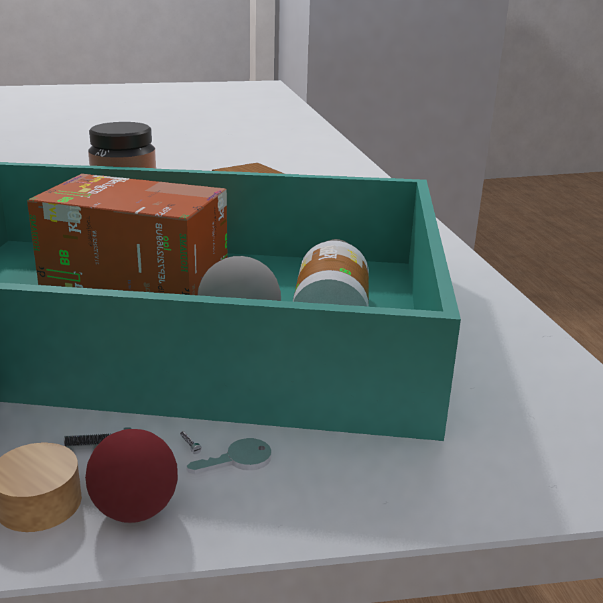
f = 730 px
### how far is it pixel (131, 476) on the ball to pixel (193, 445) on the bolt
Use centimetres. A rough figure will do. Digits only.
7

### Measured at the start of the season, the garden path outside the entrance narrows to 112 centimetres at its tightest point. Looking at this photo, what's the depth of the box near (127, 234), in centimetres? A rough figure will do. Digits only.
53

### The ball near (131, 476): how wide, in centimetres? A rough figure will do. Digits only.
4

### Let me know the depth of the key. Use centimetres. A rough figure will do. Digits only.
38

